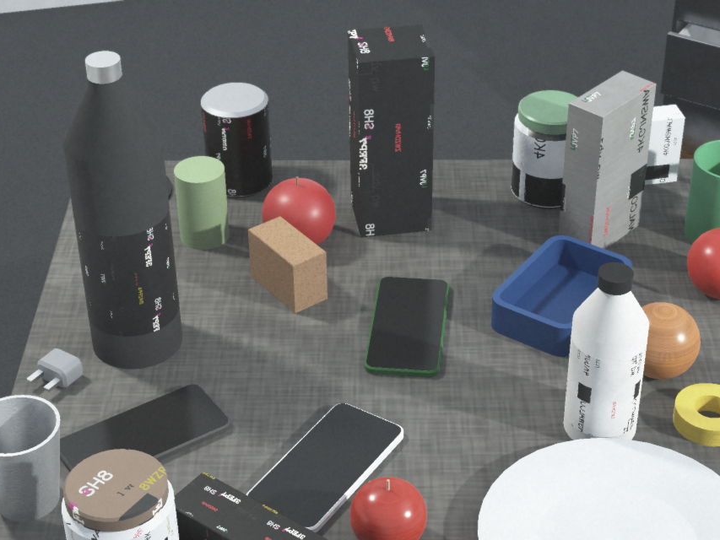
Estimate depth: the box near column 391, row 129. 1.56 m
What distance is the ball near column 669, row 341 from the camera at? 1.39 m
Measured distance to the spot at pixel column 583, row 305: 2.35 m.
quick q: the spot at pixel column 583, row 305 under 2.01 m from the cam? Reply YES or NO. NO
